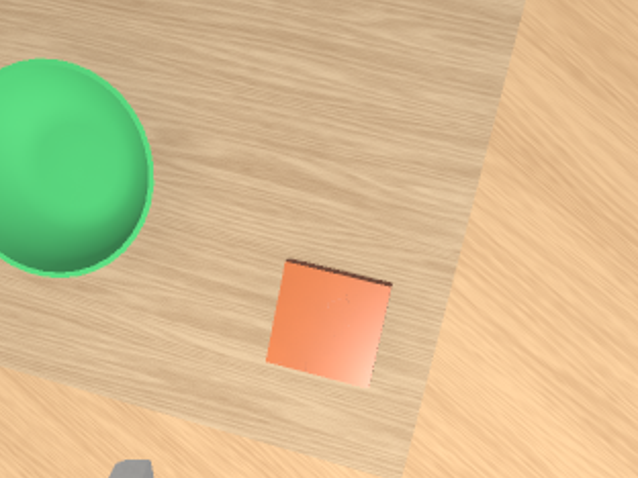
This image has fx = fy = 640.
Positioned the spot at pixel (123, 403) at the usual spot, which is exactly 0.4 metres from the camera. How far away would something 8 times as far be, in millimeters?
That comes to 3200 millimetres.

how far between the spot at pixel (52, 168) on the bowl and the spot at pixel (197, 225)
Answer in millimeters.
It comes to 89 millimetres.

